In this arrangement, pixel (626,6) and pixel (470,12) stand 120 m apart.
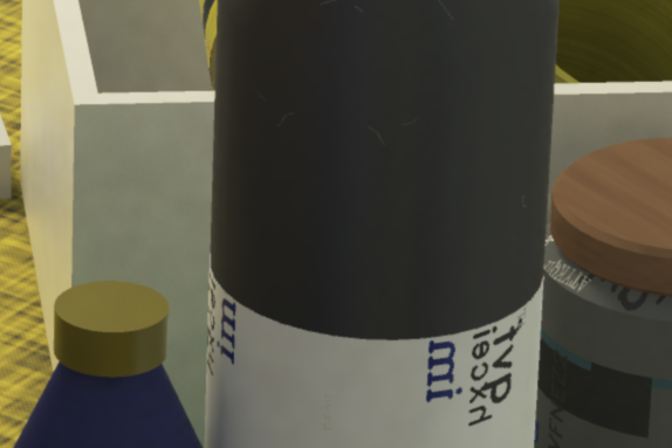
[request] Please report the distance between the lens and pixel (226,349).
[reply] It's roughly 1.4 m from the lens.
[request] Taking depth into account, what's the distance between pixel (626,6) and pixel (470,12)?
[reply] I think there's been a mix-up: it looks like 0.39 m, not 120 m.
